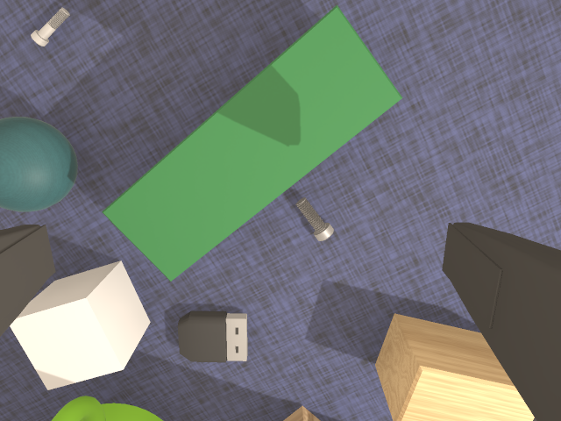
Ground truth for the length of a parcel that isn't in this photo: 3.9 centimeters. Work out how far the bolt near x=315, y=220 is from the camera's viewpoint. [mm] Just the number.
189
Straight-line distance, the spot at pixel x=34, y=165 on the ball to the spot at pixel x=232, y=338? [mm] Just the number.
122
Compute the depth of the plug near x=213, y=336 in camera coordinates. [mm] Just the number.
205
